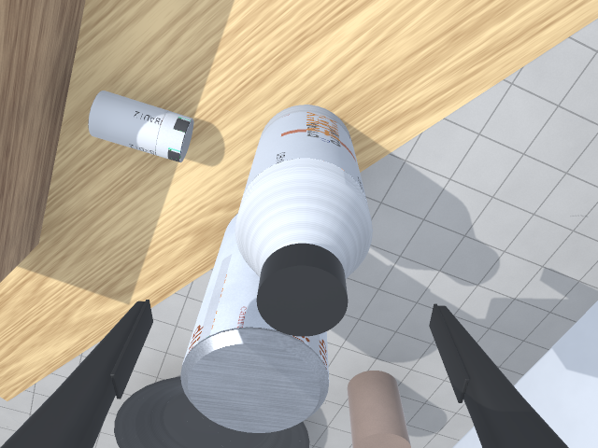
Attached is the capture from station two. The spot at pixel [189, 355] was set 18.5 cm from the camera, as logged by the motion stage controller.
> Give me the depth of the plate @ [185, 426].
About 38.9 cm.
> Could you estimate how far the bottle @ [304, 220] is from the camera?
About 15.4 cm.
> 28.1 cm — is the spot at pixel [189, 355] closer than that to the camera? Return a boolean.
True
